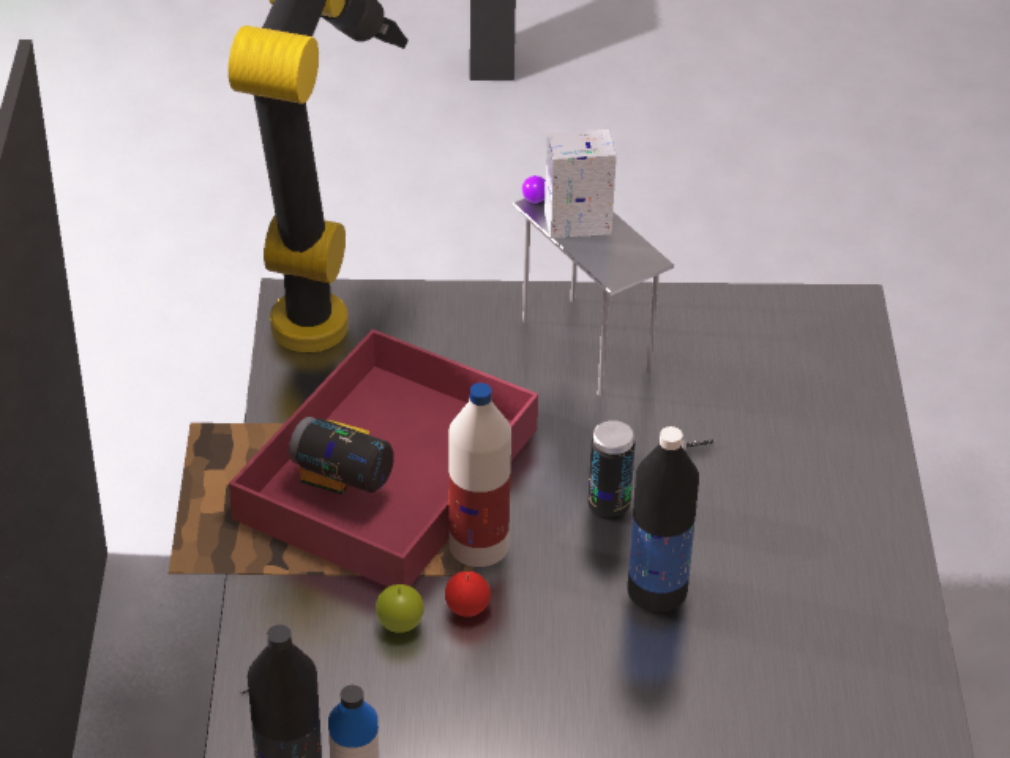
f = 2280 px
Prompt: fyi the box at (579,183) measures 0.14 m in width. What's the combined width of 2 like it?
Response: That would be 0.28 m.

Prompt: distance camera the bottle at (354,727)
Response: The depth is 4.01 m.

